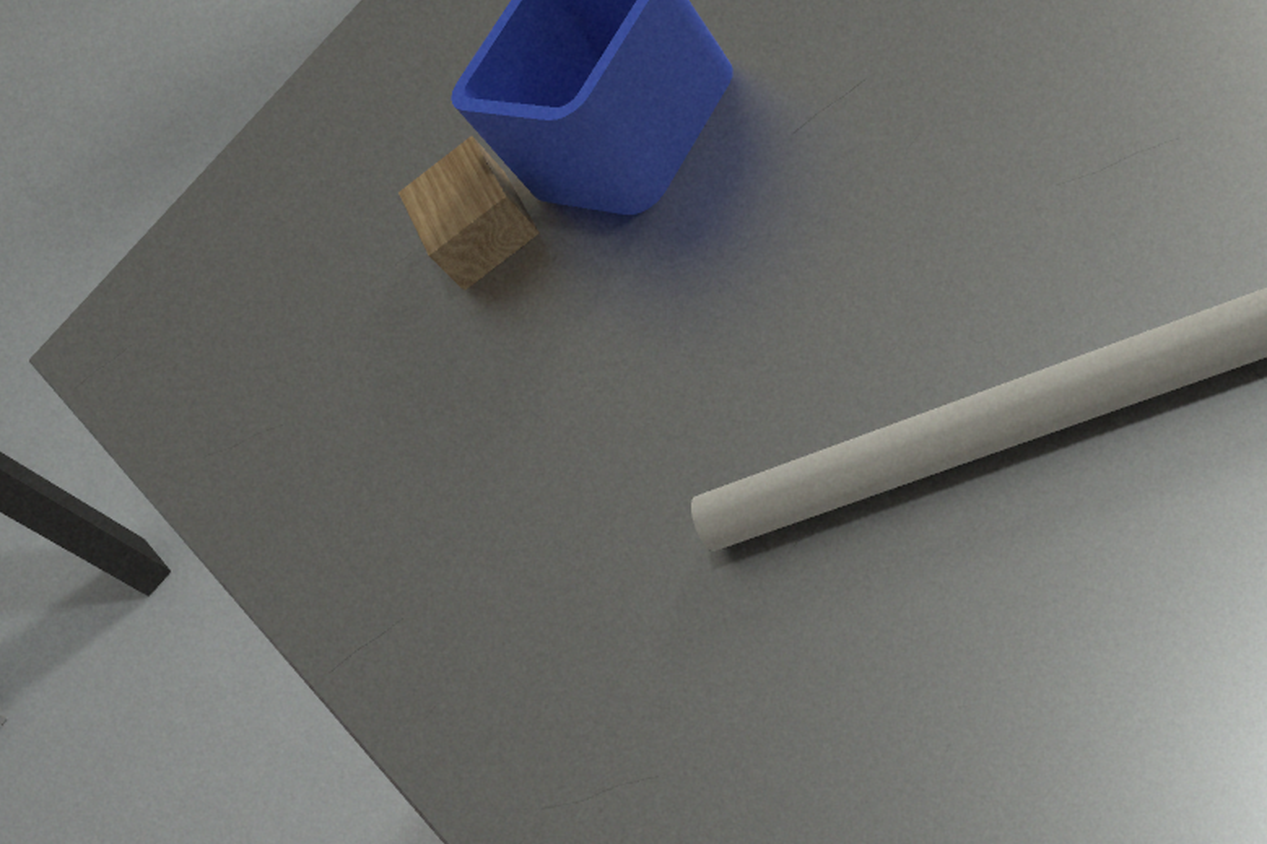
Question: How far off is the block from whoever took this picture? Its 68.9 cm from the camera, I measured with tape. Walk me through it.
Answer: Distance ≈ 68.9 cm (given)
So the depth is 68.9 cm.
